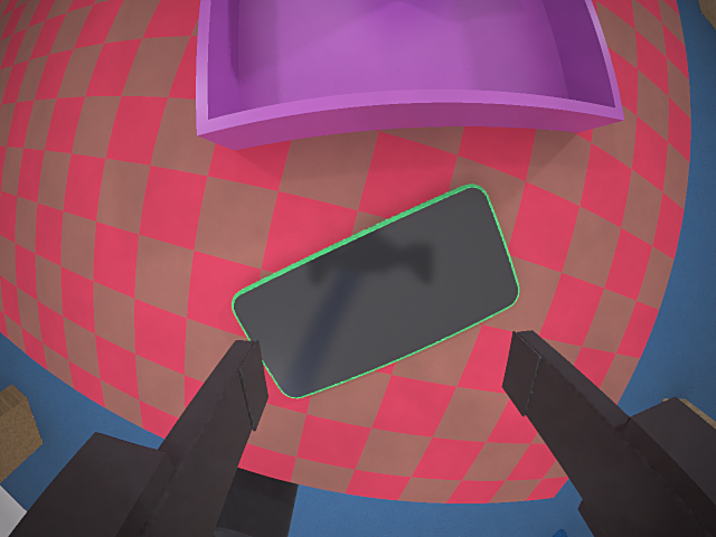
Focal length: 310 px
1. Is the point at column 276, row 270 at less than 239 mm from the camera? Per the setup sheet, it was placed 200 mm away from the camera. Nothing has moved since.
Yes.
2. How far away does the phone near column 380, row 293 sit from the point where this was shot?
193 mm.
